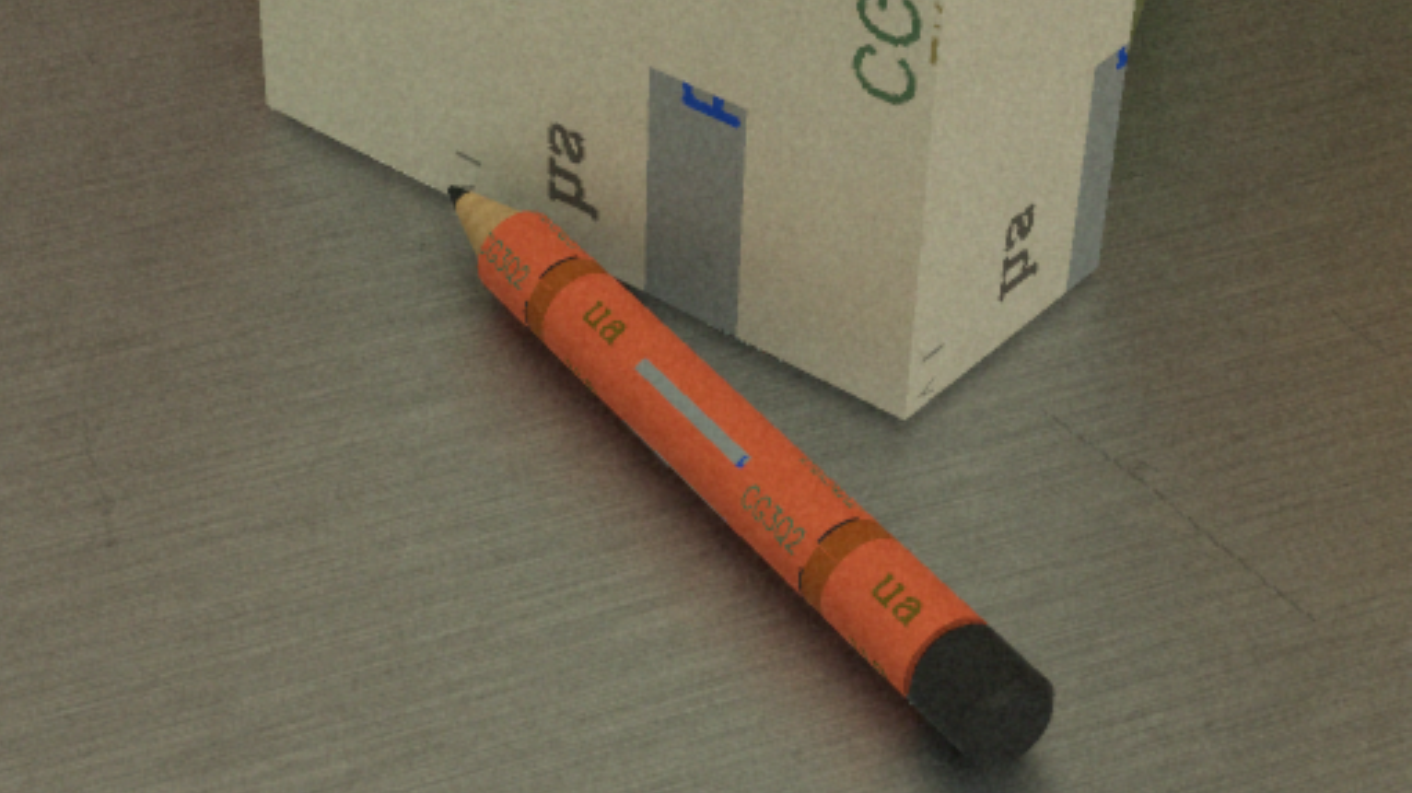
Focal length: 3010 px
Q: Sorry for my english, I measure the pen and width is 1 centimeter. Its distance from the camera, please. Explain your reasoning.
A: Real size: about 1.0 cm (your figure)
Endpoints: (707, 501), (776, 429)
Size in pixels = sqrt((776 - 707)^2 + (501 - 429)^2) = 100 px
Depth = focal length * real size / size in pixels = 3010 * 1.0 / 100 = 30.1 cm
